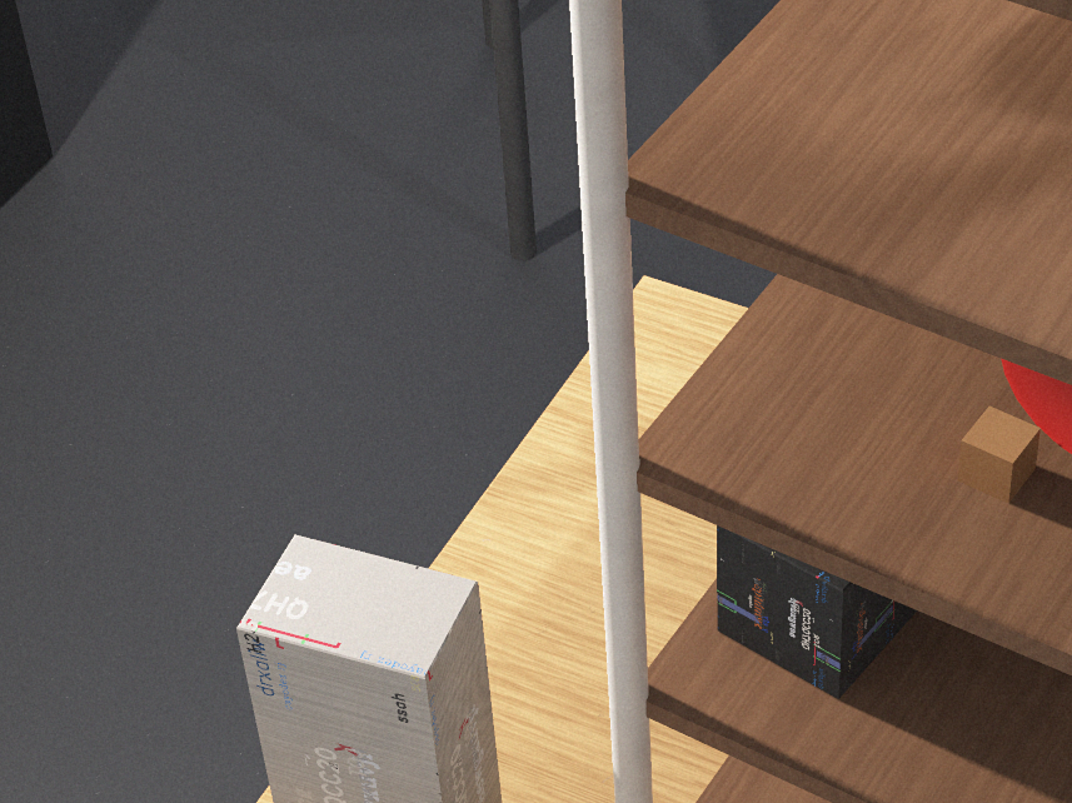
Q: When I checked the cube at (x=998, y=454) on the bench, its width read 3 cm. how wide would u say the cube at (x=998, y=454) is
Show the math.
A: True size ~ 3.0 cm (your figure)
No estimate is needed, so the answer is 3.0 cm.
